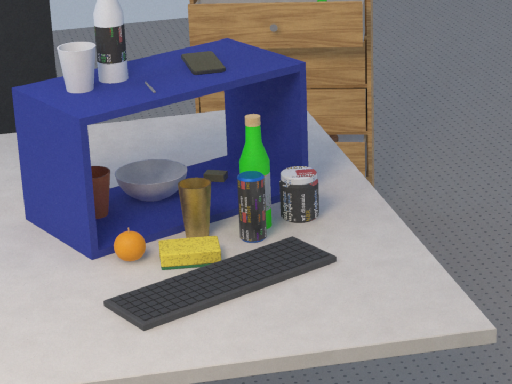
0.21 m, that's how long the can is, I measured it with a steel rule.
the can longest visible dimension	0.21 m
